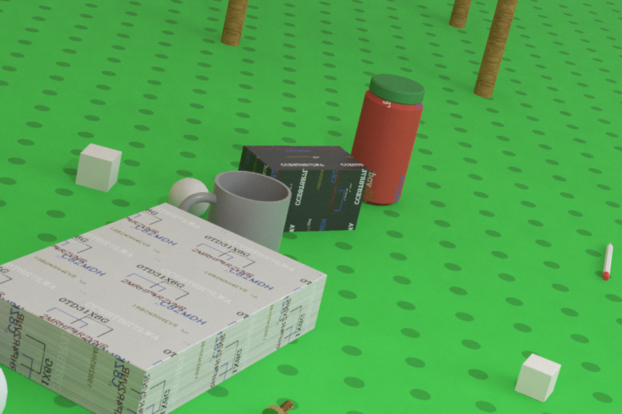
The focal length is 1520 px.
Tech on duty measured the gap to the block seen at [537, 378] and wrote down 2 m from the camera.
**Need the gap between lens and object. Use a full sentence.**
The distance between the lens and the block seen at [537, 378] is 2 m.

